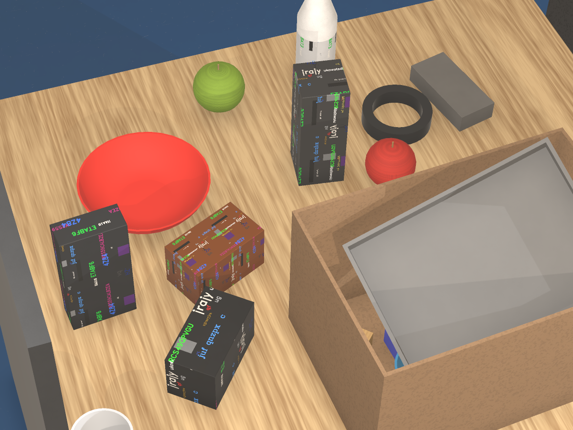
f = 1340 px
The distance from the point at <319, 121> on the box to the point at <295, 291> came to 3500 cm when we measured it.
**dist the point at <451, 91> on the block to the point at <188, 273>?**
I'd say 54 cm.

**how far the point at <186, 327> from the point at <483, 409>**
roughly 38 cm

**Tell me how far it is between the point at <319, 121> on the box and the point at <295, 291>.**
3500 cm can't be right. It looks like about 26 cm.

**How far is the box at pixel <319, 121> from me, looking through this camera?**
Around 186 cm.

